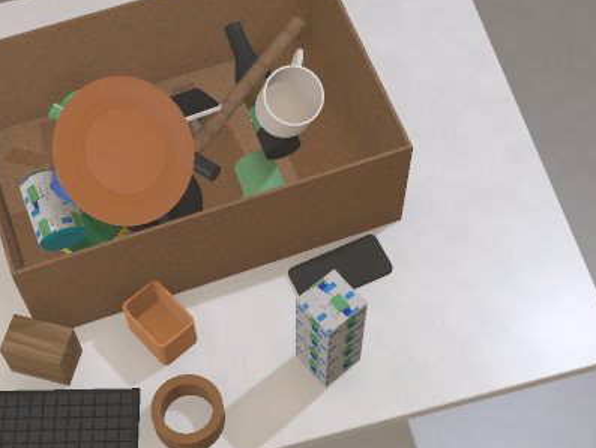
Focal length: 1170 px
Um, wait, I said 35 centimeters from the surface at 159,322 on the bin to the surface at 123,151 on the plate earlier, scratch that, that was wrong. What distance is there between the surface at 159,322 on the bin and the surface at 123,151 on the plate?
28 centimeters

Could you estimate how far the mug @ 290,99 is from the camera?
181 centimeters

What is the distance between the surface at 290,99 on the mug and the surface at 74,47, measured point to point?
36 centimeters

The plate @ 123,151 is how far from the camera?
172 centimeters

